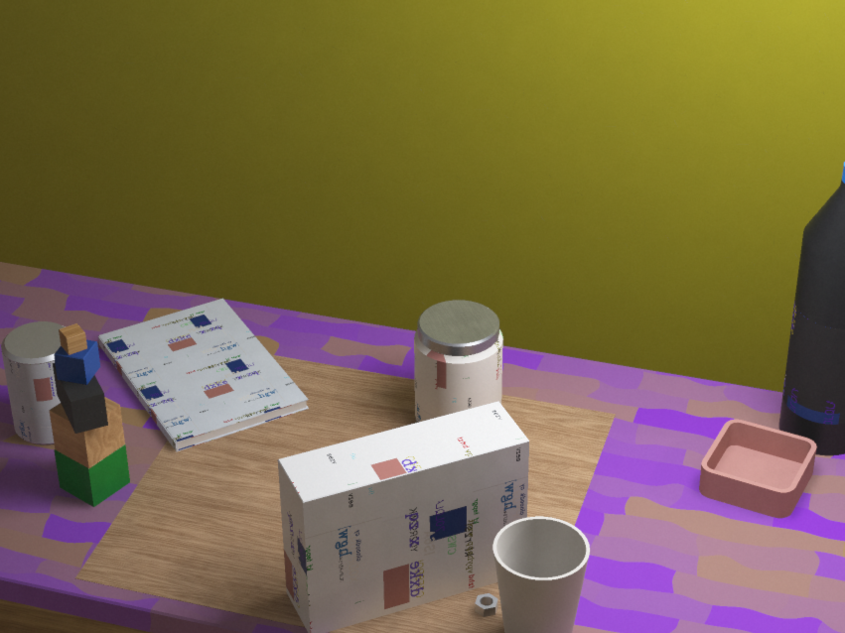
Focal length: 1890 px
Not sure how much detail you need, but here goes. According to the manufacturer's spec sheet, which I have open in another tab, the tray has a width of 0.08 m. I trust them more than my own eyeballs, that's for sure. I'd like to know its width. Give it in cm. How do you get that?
Physical size = 8.0 cm (from the question)
No estimate is needed, so the answer is 8.0 cm.
